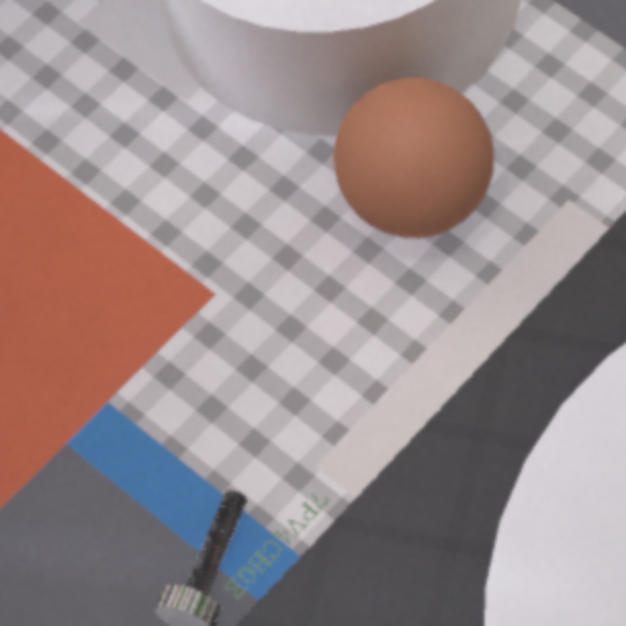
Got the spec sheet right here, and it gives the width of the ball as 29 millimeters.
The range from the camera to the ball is 507 millimeters.
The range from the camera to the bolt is 489 millimeters.
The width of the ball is 29 millimeters.
